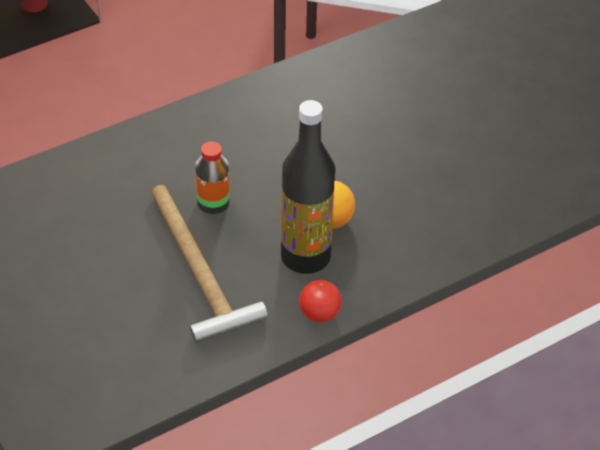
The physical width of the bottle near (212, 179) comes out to 5 cm.
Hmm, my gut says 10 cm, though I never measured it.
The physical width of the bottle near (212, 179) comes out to 5 cm.
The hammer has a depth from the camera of 197 cm.
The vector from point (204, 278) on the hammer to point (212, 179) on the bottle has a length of 16 cm.
